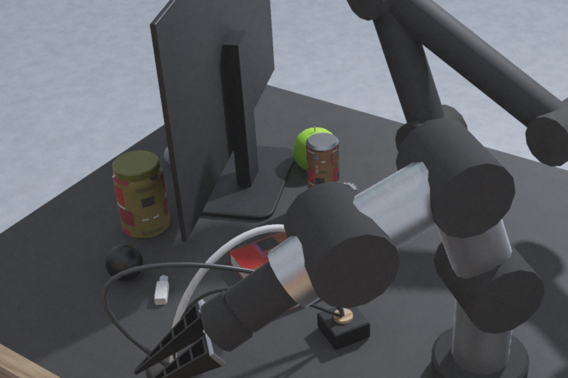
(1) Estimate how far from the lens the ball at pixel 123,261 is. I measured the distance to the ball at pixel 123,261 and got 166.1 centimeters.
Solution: The ball at pixel 123,261 is at a depth of 166.1 centimeters.
